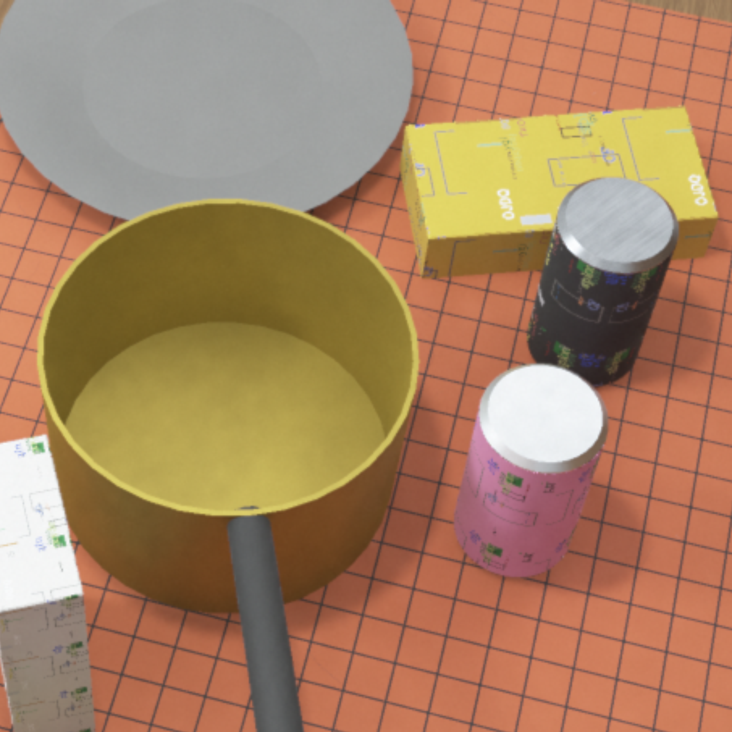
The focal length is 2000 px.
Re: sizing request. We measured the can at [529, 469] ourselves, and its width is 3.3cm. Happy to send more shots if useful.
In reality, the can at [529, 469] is 3.3cm wide.
